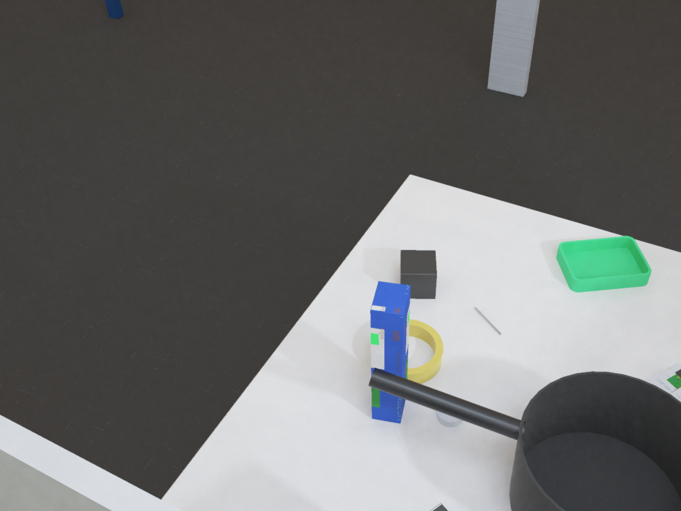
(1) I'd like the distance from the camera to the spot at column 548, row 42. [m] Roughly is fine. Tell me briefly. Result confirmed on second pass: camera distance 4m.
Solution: You said it's 4m.
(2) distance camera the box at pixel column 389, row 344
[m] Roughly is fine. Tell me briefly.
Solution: The depth is 1.17m.
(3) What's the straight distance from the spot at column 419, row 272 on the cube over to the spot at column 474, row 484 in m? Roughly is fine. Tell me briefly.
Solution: Straight line: 0.42m.
